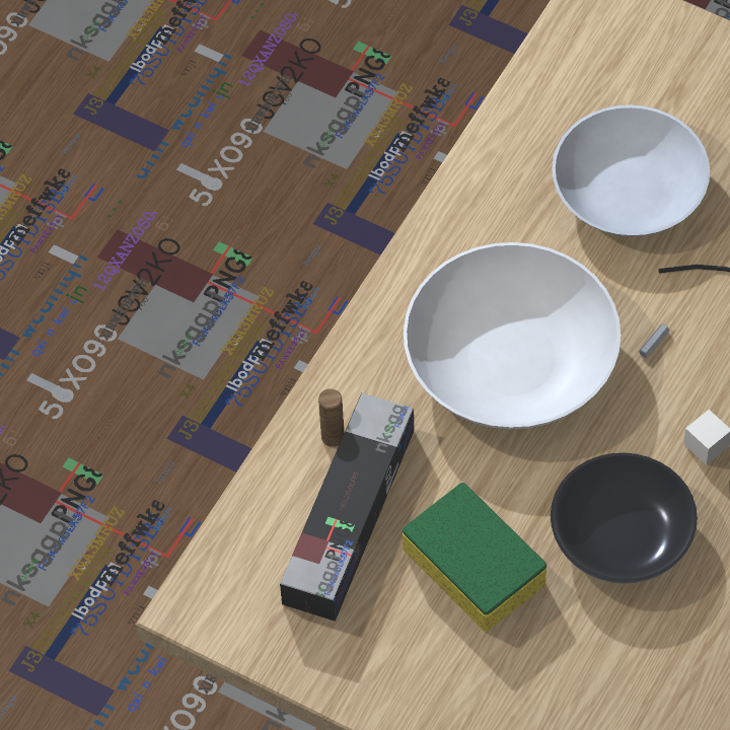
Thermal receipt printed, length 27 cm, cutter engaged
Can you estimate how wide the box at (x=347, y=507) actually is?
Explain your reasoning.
Depth ≈ 290.1 cm
Endpoints: (318, 494), (377, 518)
Apparent size = sqrt((377 - 318)^2 + (518 - 494)^2) = 64 px
Focal length ≈ 3420 px
True size = depth * apparent size / focal length = 290.1 * 64 / 3420 = 5.4 cm
